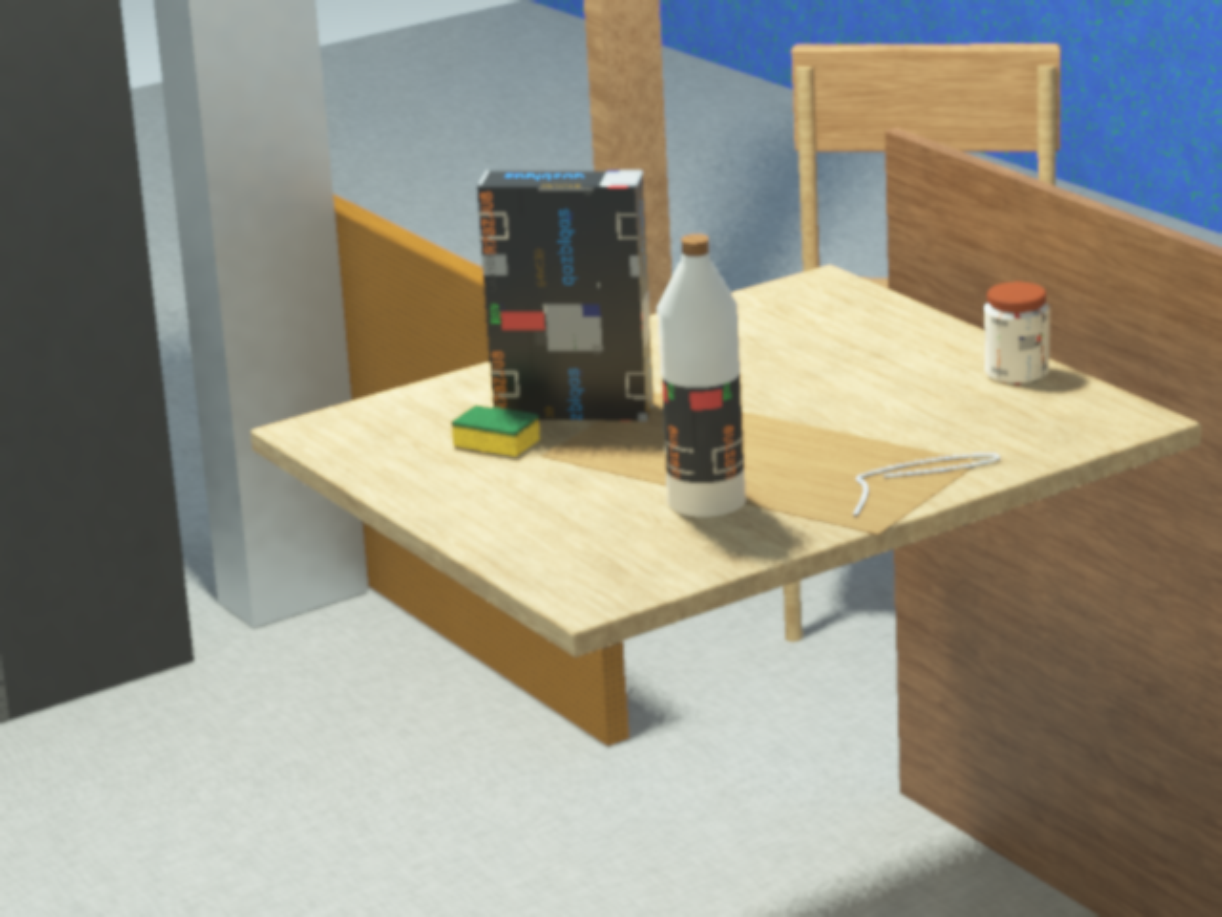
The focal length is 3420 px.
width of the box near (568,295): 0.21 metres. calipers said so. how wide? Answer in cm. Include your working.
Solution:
True size ≈ 21.0 cm (your figure)
There's nothing to calculate: the width is 21.0 cm.
